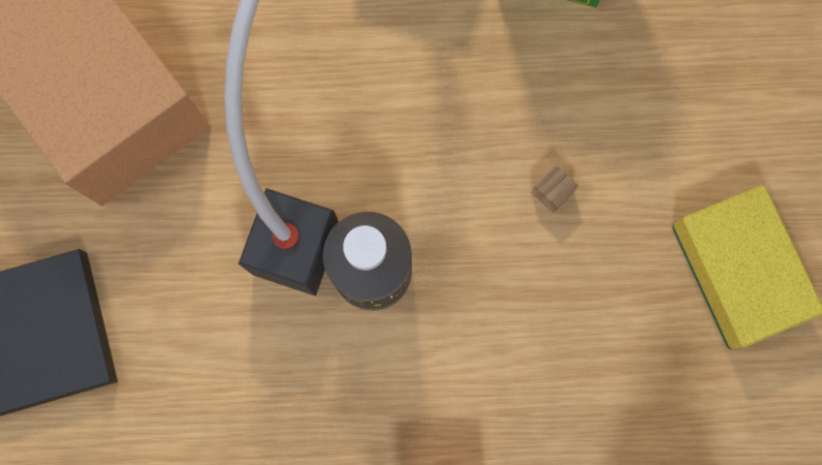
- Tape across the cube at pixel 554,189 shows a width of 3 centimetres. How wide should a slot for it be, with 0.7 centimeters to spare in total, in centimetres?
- 3.7 centimeters
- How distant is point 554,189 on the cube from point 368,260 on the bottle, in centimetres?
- 20.2 centimeters
